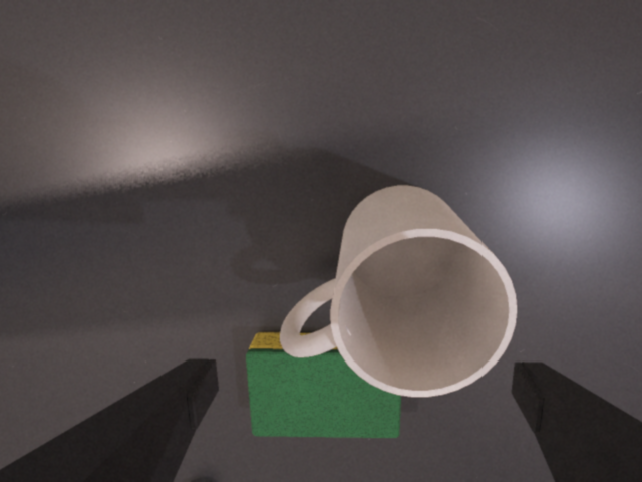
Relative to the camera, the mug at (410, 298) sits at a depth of 259 mm.
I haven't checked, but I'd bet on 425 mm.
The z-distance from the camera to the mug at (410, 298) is 259 mm.
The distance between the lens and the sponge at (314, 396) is 265 mm.
